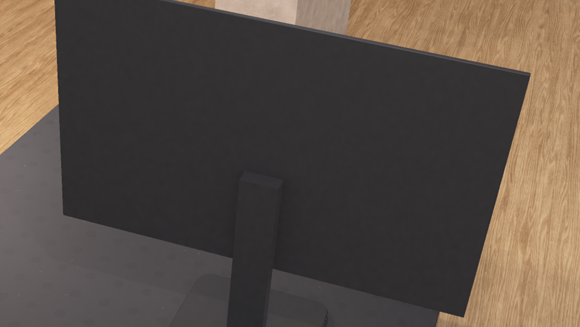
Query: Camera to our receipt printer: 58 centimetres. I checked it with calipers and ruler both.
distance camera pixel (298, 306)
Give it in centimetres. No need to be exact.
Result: 145 centimetres.
